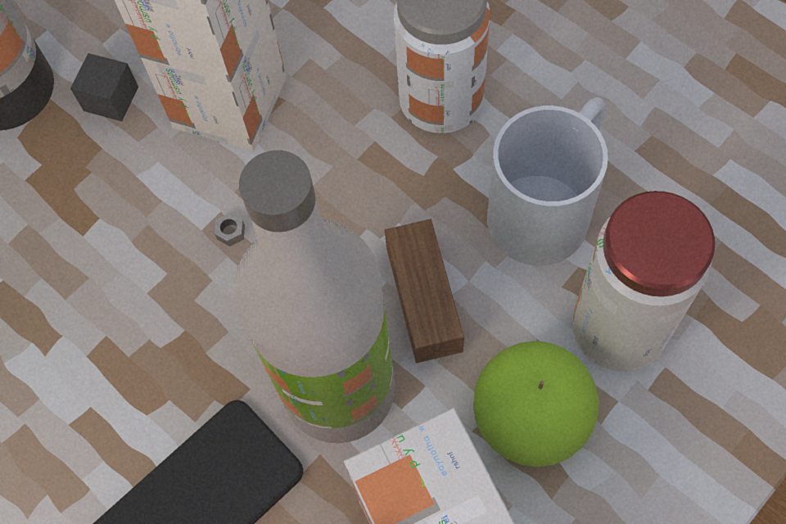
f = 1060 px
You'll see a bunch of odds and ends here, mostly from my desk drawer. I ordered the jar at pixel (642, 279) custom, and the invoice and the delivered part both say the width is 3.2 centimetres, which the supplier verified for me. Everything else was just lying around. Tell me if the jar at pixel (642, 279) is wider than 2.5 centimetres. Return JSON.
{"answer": true}
